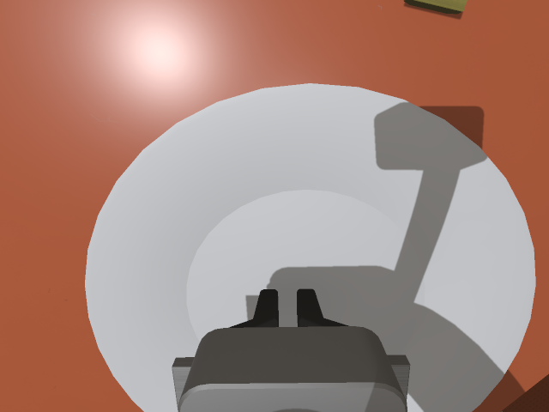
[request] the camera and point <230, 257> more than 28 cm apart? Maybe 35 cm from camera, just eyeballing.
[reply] Nope
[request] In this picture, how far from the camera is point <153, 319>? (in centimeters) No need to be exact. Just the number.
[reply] 18
